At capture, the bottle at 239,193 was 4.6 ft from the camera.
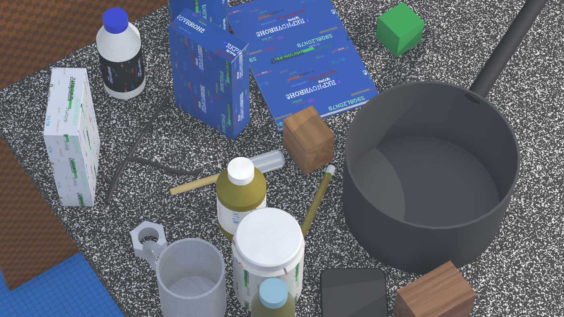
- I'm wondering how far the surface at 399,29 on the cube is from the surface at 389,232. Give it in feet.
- 1 ft
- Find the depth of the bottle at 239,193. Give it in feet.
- 4.6 ft
